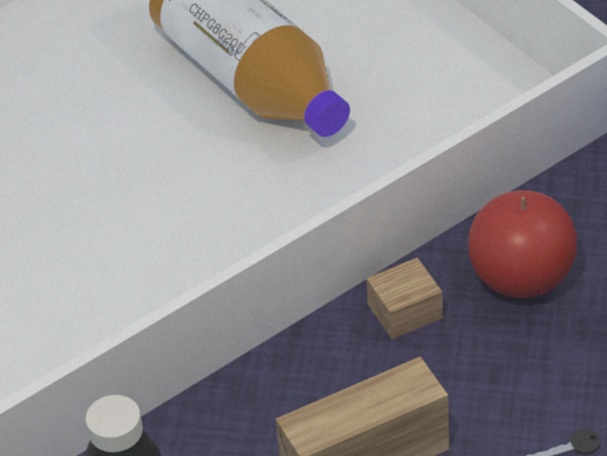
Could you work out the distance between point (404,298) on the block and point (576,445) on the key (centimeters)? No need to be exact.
~15 cm

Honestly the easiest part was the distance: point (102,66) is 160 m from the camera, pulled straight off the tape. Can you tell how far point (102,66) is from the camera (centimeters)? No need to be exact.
It looks closer to 164 cm, so I'd double-check that 160 m.

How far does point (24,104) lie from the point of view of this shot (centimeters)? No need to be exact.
~162 cm

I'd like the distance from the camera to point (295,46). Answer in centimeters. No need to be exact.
~155 cm

